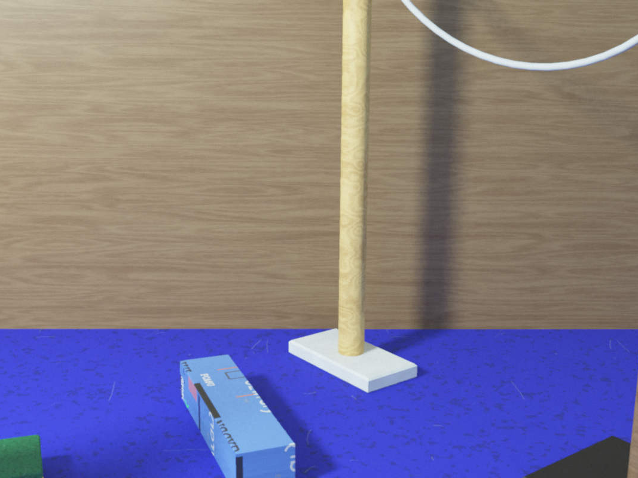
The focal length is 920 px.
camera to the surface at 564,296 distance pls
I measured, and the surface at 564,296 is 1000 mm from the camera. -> 1000 mm.
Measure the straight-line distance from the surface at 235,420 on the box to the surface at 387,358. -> Straight line: 222 mm.
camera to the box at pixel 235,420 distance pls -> That's 708 mm.
